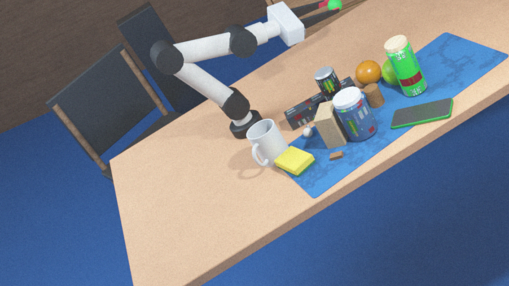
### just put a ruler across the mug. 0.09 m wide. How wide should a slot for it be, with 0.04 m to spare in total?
0.13 m

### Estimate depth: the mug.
about 1.81 m

